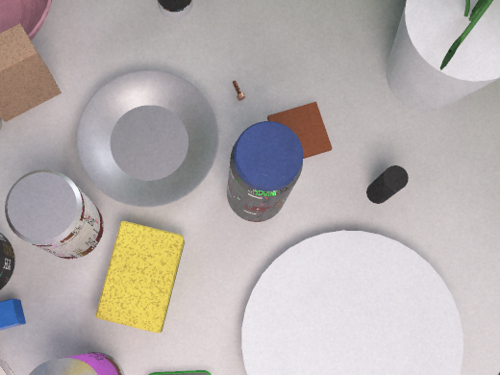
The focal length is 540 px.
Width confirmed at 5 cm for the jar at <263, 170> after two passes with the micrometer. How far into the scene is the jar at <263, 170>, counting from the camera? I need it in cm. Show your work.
True span = 5.0 cm (from the question)
Edges: (231, 155), (293, 186)
Span in the image = √((293 - 231)² + (186 - 155)²) = 69 px
Distance = focal length · true span / span in the image = 540 · 5.0 / 69 = 39.1 cm
